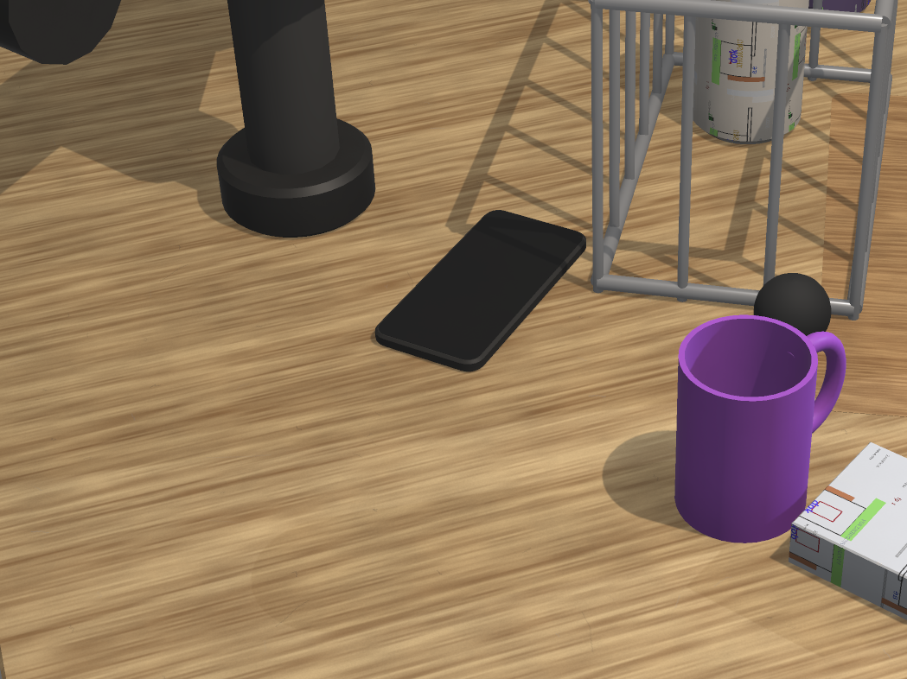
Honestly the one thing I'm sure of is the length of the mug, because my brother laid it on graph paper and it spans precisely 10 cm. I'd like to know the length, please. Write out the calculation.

Physical span = 10.0 cm (from the question)
There's nothing to calculate: the length is 10.0 cm.
